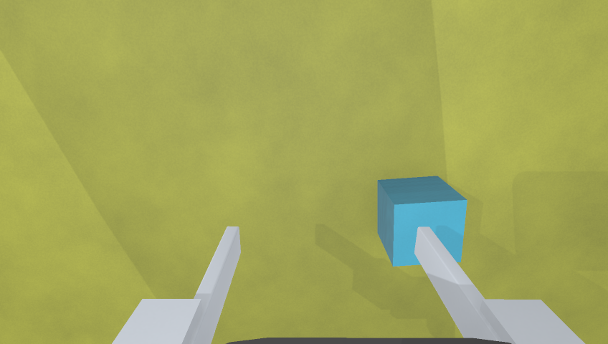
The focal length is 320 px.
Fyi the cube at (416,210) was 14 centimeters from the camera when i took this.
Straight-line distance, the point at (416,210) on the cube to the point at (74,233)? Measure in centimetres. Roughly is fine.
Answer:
18
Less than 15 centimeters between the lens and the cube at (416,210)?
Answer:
yes
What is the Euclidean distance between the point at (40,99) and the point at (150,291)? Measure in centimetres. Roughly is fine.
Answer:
12
